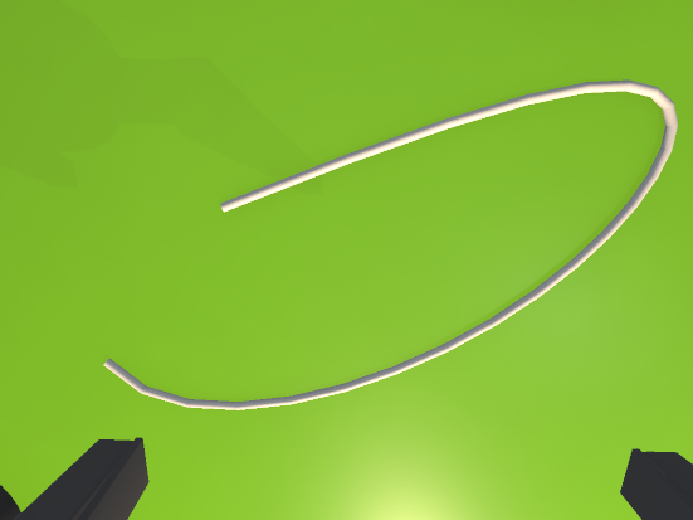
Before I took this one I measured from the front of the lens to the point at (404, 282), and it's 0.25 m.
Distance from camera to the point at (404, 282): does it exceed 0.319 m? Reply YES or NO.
NO

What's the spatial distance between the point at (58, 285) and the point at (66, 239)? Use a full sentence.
The segment joining the point at (58, 285) and the point at (66, 239) has a length of 0.031 m.

